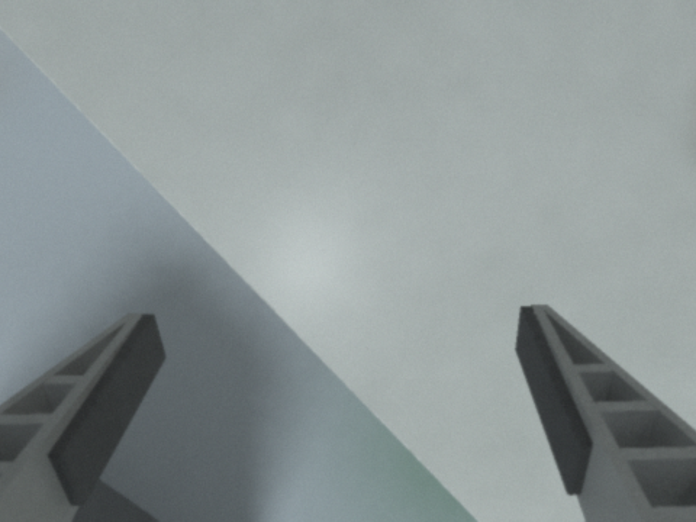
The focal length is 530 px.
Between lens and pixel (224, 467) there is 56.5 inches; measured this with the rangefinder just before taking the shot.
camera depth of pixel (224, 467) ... 56.5 inches
